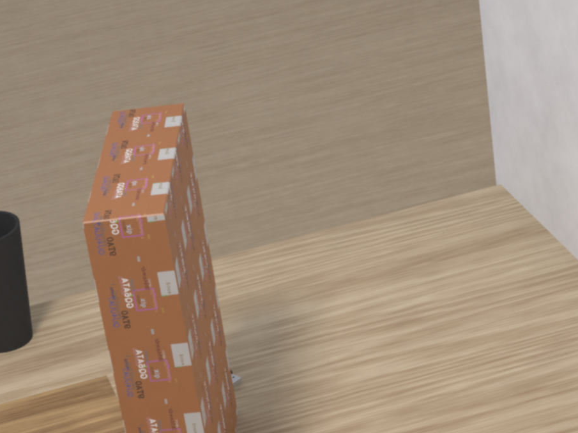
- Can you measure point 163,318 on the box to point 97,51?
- About 3.27 m.
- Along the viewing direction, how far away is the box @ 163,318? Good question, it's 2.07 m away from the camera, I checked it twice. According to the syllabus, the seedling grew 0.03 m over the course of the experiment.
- 2.07 m.
